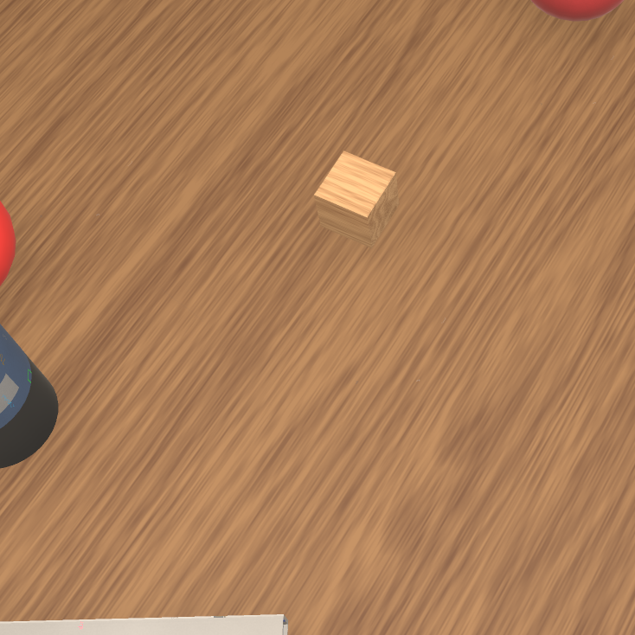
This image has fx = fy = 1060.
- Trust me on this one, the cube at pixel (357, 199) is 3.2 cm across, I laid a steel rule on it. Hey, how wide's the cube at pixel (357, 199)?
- 3.2 cm
